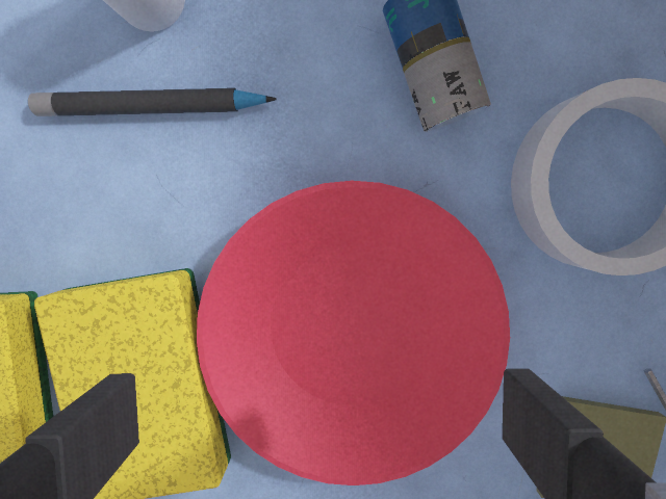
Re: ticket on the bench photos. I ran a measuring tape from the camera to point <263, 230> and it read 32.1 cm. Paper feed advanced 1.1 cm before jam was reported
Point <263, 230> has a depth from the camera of 32.1 cm.
